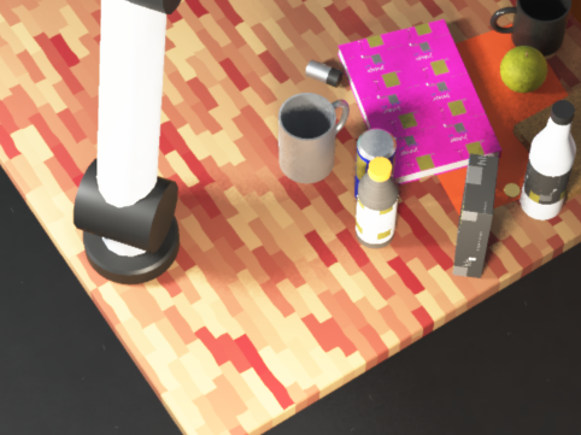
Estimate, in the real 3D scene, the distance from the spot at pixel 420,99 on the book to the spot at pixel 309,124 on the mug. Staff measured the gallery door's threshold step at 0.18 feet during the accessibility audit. 0.6 feet
